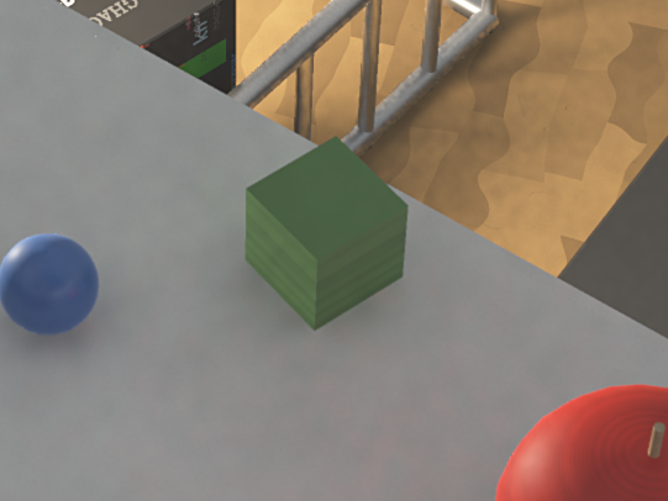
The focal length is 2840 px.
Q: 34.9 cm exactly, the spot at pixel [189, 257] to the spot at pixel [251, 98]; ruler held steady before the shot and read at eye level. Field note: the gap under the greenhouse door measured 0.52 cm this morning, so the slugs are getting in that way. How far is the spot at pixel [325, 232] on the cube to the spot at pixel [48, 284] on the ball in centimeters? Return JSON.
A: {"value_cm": 6}
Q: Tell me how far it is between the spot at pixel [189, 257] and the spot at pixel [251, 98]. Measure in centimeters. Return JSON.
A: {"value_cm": 34.9}
